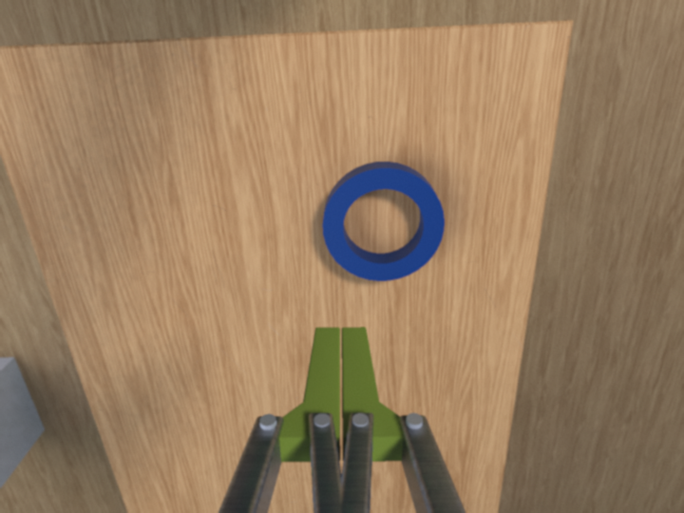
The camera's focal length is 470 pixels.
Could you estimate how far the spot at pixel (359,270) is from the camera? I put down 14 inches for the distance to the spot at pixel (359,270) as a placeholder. ~18.4 inches
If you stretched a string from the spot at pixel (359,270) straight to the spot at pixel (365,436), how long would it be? ~13.5 inches
